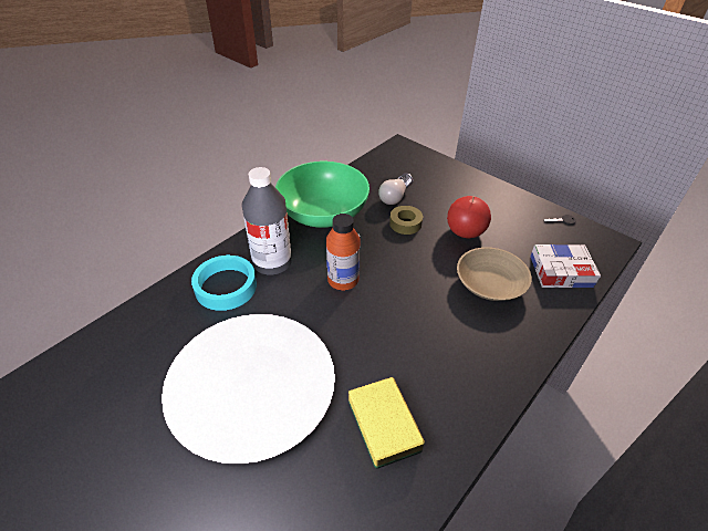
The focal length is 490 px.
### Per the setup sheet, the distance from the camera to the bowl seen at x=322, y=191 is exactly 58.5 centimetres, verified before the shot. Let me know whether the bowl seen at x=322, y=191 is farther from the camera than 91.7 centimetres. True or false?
False.

